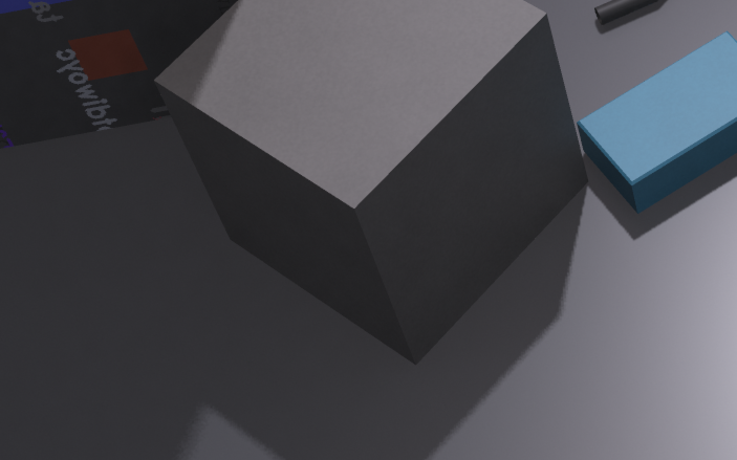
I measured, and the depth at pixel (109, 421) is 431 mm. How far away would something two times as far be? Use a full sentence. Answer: That would be 862 mm.
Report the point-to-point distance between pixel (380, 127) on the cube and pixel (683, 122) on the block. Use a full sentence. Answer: Measured point to point, pixel (380, 127) on the cube and pixel (683, 122) on the block are 68 mm apart.
